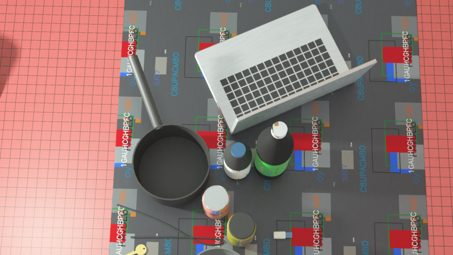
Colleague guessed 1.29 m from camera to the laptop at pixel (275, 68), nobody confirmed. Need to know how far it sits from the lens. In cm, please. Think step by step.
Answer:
Real size ≈ 32.0 cm
Opposite edges: (212, 94), (335, 41)
Apparent size = sqrt((335 - 212)^2 + (94 - 41)^2) = 134 px
Focal length ≈ 750 px
Distance from the camera = focal length * real size / apparent size = 750 * 32.0 / 134 = 179.1 cm
